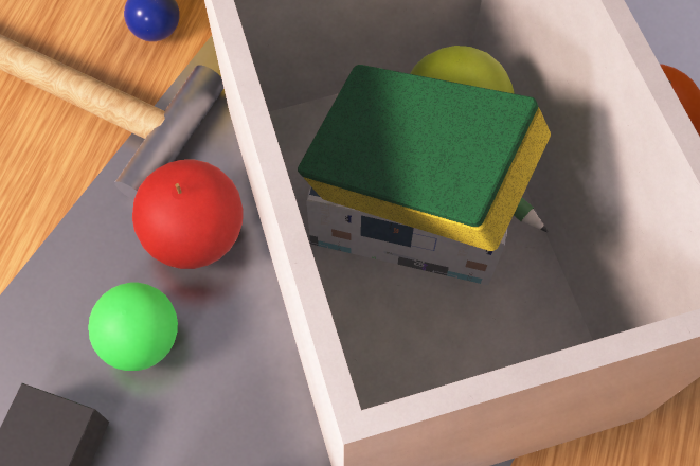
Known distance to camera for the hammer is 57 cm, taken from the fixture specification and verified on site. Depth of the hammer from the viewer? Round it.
57 cm
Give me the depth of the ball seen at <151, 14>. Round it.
approx. 58 cm
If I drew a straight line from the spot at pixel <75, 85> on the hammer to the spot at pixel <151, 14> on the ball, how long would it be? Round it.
approx. 7 cm
